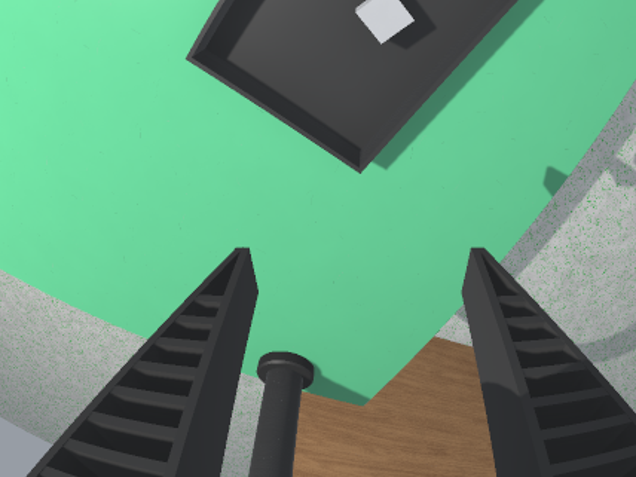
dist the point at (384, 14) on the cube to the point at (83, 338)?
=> Looks like 208.6 centimeters.
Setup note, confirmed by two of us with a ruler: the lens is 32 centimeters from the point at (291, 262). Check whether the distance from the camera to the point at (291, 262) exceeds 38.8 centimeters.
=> No
